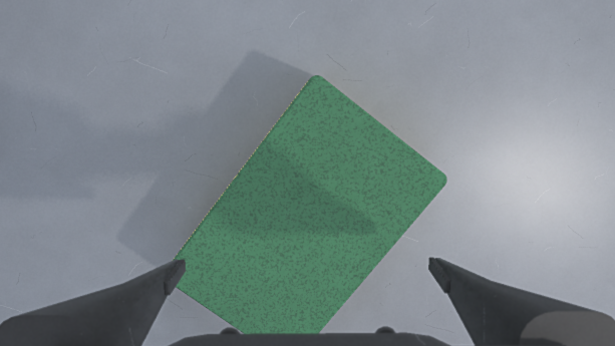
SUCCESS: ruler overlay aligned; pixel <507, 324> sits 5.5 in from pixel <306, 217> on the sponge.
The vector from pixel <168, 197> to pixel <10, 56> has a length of 5.6 in.
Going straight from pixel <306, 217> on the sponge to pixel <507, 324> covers 5.5 in.
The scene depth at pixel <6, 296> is 13.2 in.
